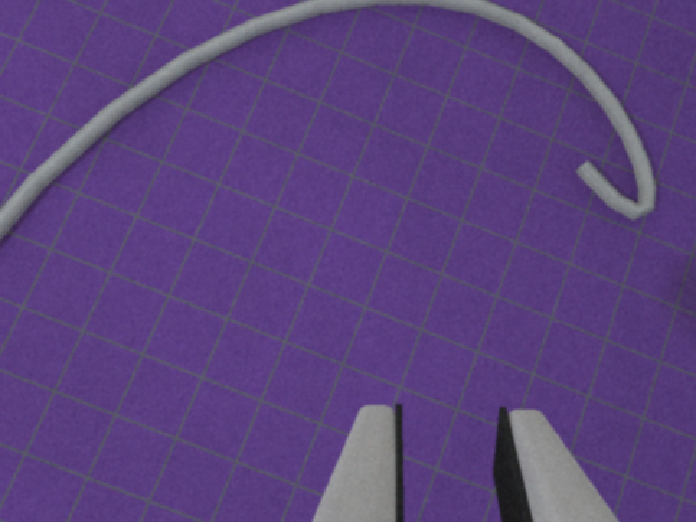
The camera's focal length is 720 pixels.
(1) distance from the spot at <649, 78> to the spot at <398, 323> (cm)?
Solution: 13.5 cm.
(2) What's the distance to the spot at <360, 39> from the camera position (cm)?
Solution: 26.5 cm.
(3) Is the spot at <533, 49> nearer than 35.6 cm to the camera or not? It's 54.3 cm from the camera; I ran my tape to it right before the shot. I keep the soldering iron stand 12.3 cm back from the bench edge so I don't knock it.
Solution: No.
